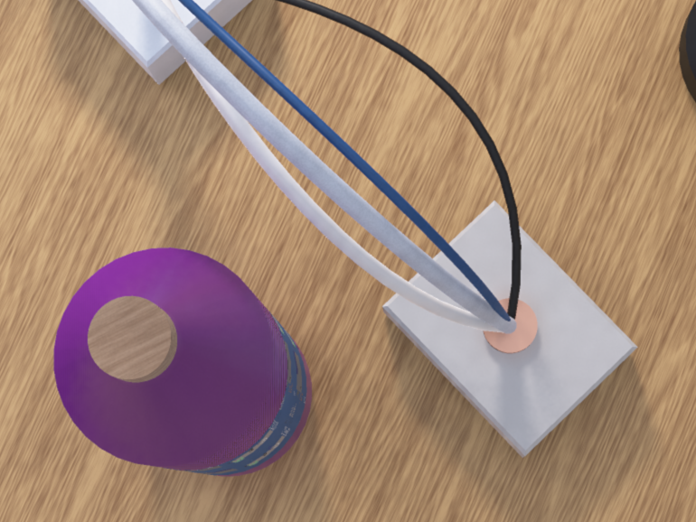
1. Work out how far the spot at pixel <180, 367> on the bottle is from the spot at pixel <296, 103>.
Roughly 12.6 centimeters.
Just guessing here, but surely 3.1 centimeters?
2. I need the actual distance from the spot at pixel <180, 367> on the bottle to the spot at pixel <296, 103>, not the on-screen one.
Roughly 12.6 centimeters.
